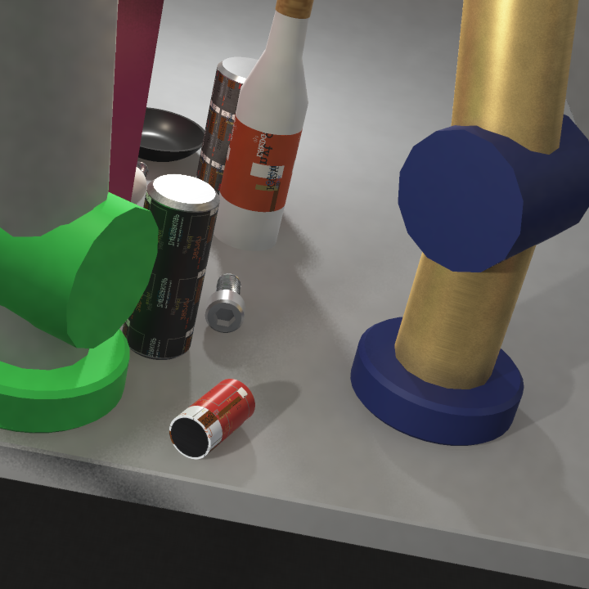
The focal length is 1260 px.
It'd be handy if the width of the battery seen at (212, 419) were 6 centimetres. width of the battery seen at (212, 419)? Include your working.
Distance ≈ 86.0 cm
Endpoints: (197, 400), (227, 437)
Apparent span = √((227 − 197)² + (437 − 400)²) = 48 px
Actual span = distance × apparent span / focal length = 86.0 × 48 / 1260 = 3.3 cm
